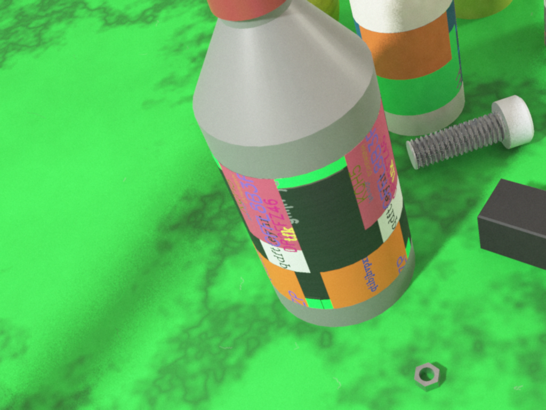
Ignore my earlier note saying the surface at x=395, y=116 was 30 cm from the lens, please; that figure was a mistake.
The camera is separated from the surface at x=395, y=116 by 40.3 cm.
